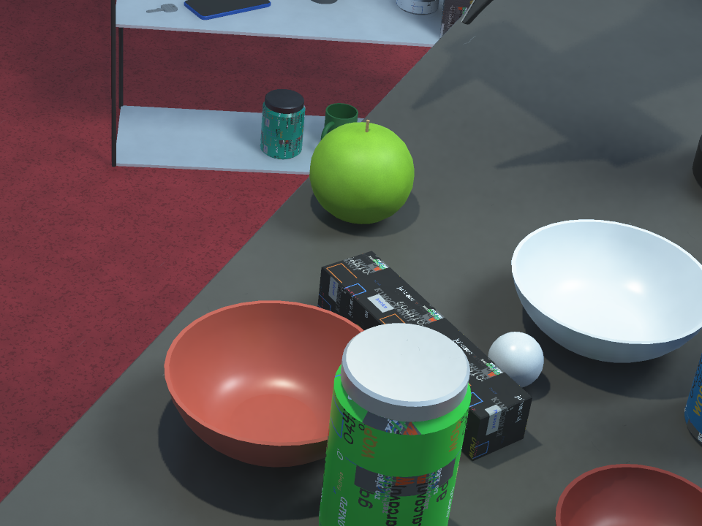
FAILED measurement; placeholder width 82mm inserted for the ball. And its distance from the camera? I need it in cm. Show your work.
Physical span ≈ 3.7 cm
Edge pixels: (499, 337), (539, 373)
Span in pixels = √((539 − 499)² + (373 − 337)²) = 54 px
Focal length ≈ 1420 px
Distance = focal length × physical span ÷ span in pixels = 1420 × 3.7 ÷ 54 = 97.3 cm
